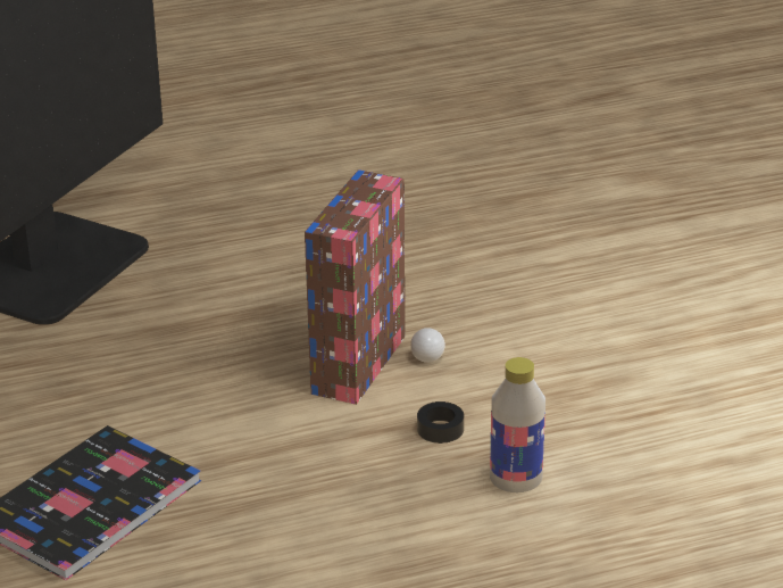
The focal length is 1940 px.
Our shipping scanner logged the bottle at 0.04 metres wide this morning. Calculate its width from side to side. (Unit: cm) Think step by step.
True size = 4.0 cm, as given
There's nothing to calculate: the width is 4.0 cm.
